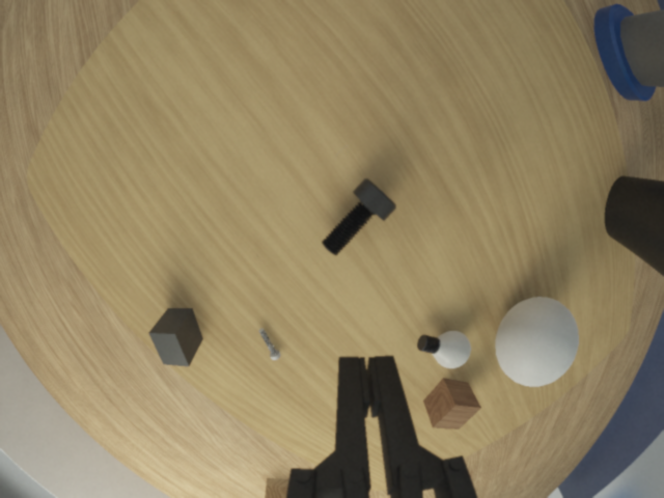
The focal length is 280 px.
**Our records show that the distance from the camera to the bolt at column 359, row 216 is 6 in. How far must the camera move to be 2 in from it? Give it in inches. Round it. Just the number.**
4

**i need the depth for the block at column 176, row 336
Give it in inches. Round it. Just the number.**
6

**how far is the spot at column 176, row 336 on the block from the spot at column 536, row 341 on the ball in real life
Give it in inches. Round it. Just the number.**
9

